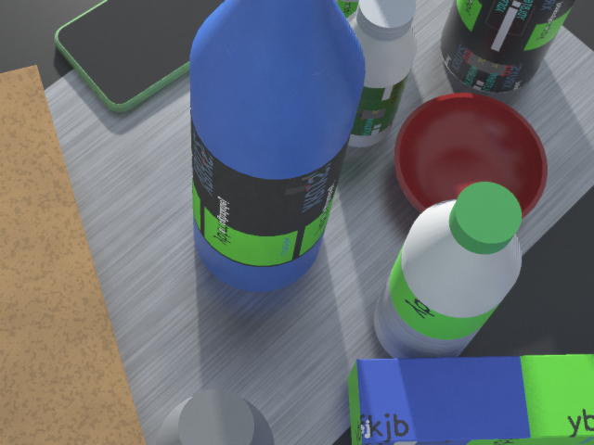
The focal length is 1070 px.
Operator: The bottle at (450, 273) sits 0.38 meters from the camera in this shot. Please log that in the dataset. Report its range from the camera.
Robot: 0.38 meters
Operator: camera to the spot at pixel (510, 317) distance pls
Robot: 0.478 meters
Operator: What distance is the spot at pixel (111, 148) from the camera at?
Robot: 0.495 meters
